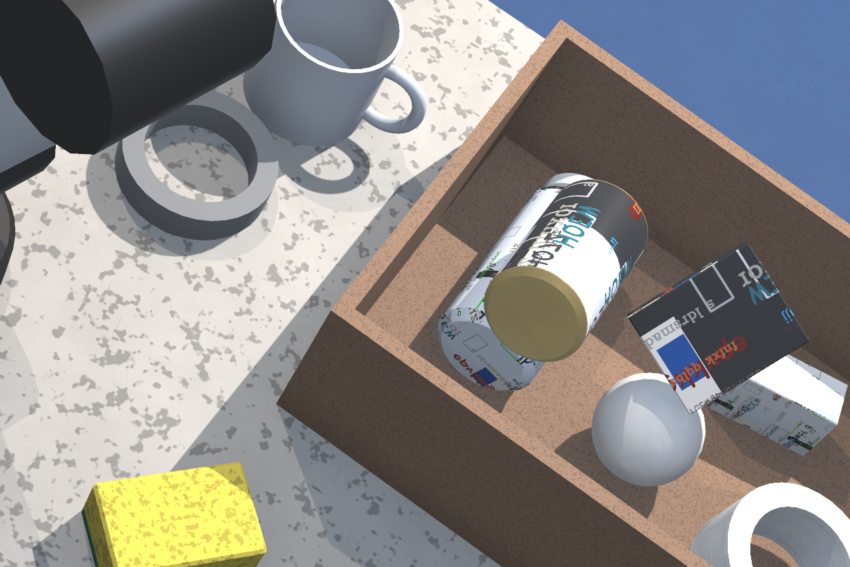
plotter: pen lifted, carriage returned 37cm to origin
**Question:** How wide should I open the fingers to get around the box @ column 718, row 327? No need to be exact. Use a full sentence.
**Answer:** The width across the box @ column 718, row 327 works out to 9cm.

